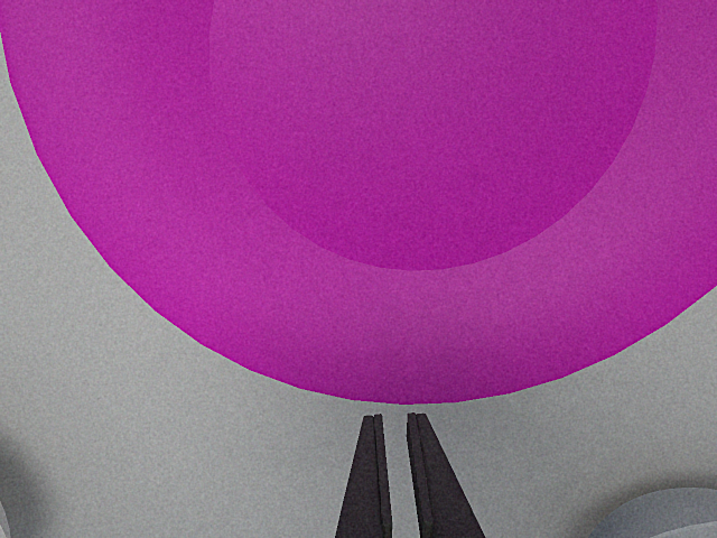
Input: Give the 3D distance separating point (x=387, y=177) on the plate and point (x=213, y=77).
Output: 63 millimetres
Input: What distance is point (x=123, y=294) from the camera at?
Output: 211 millimetres
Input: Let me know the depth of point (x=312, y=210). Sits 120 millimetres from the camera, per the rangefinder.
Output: 120 millimetres
